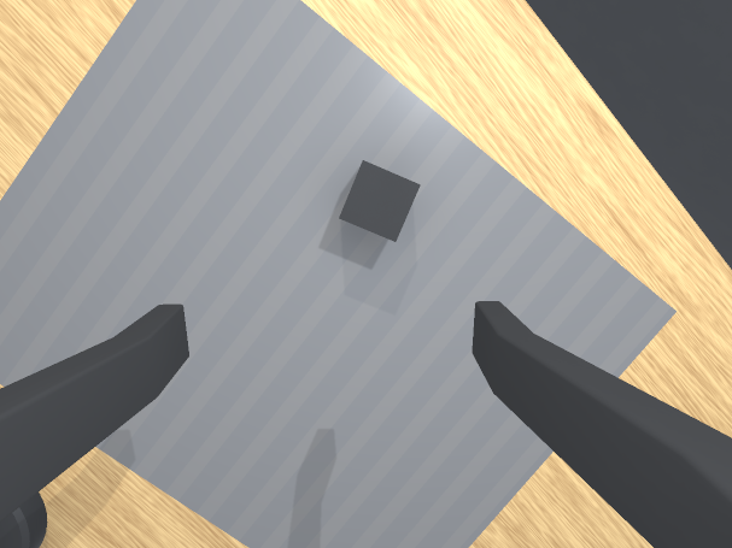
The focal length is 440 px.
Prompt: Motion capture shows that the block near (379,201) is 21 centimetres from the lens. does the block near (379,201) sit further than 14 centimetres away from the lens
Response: Yes

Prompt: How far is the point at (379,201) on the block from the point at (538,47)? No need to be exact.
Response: 12 centimetres

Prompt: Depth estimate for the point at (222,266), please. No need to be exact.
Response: 24 centimetres

